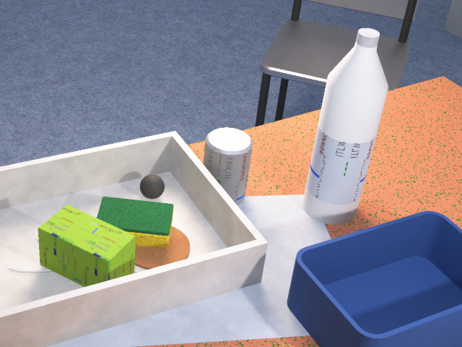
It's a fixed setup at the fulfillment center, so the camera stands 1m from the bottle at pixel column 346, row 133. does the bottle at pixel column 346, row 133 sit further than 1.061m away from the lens no
